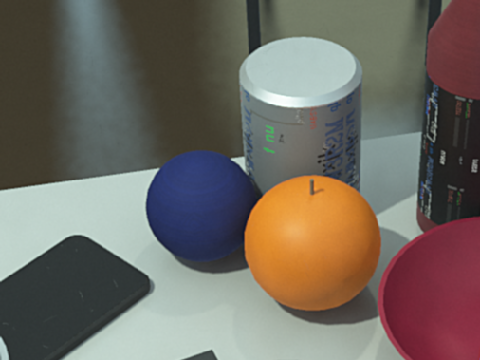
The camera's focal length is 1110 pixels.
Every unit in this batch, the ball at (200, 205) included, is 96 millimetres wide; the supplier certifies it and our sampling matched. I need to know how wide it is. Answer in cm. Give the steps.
Actual size: about 9.6 cm (as stated)
No estimate is needed, so the answer is 9.6 cm.
